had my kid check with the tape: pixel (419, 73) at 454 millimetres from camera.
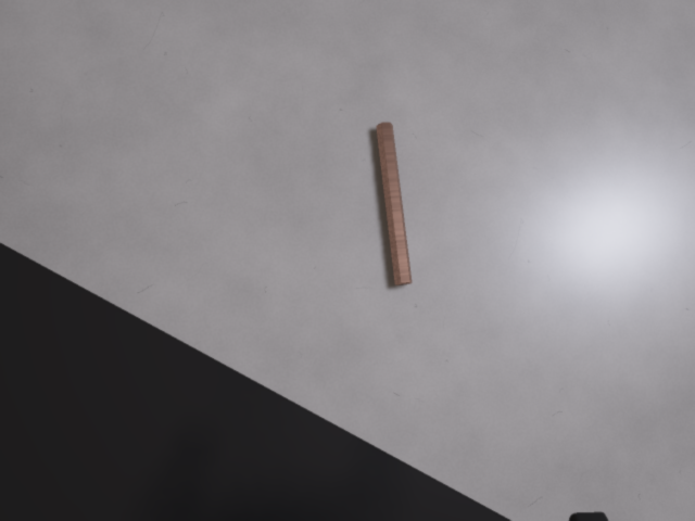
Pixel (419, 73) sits 454 millimetres from the camera.
